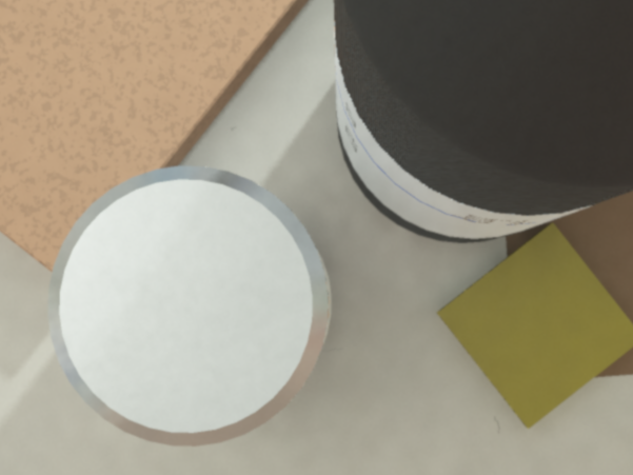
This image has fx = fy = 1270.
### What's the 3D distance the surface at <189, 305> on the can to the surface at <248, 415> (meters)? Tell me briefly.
Approximately 0.032 m.

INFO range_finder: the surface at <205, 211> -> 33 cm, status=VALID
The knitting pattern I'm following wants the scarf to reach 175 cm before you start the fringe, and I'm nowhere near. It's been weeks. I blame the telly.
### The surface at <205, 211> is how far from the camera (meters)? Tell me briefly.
The camera is 0.33 m from the surface at <205, 211>.

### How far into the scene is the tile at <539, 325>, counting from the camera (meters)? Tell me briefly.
The camera is 0.429 m from the tile at <539, 325>.

